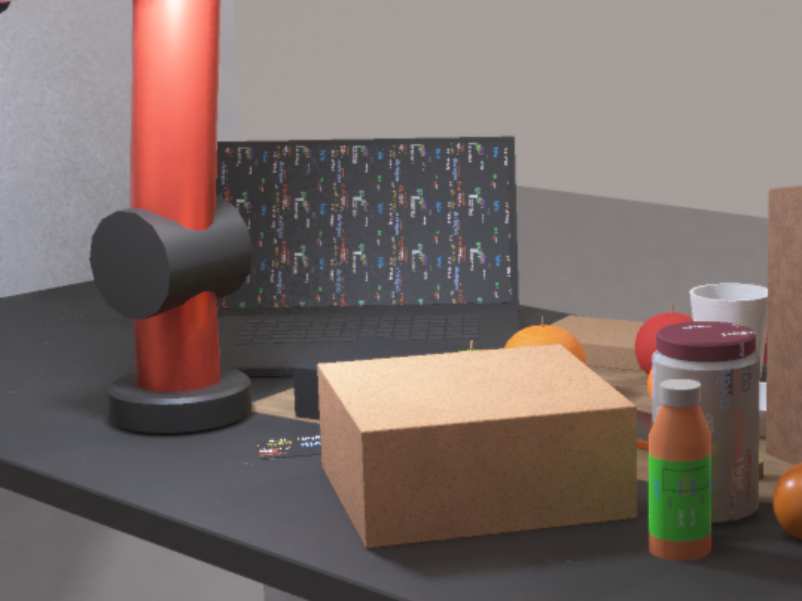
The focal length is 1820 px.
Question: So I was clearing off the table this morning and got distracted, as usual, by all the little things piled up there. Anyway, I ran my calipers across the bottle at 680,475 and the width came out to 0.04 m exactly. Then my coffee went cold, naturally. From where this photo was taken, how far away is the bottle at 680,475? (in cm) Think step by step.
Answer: True span = 4.0 cm (from the question)
Endpoints: (649, 470), (710, 470)
Span in pixels = 710 - 649 = 61 px
Distance from the camera = focal length * true span / span in pixels = 1820 * 4.0 / 61 = 119.3 cm
